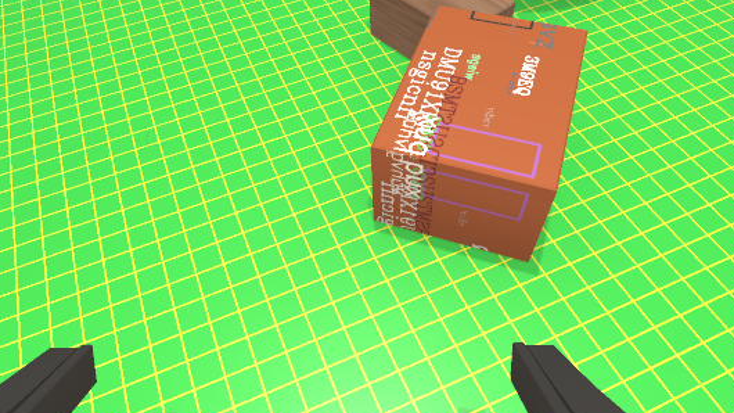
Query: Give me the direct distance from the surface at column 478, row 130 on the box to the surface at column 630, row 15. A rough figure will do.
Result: 7 inches.
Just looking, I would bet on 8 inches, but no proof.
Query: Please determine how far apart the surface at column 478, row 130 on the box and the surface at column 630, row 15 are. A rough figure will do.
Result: 7 inches.
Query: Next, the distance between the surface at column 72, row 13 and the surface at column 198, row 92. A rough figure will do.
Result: 5 inches.
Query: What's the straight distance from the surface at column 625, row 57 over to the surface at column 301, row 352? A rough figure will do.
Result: 9 inches.
